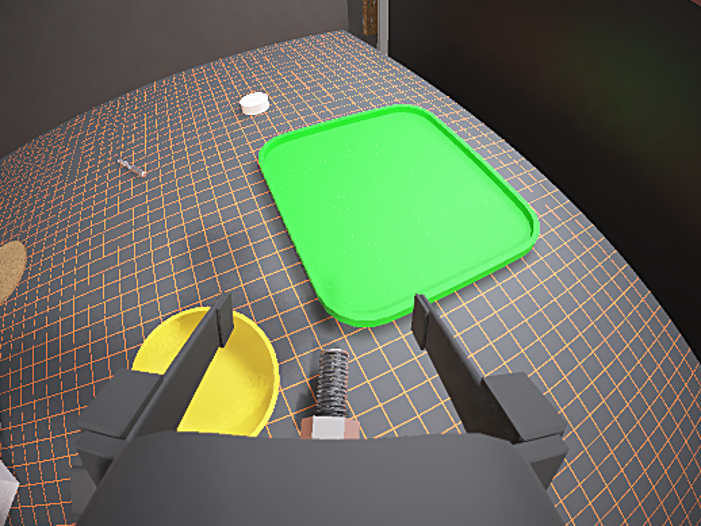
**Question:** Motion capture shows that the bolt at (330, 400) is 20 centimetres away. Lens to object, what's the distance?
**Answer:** 20 centimetres

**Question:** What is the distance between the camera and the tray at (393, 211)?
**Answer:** 31.1 centimetres

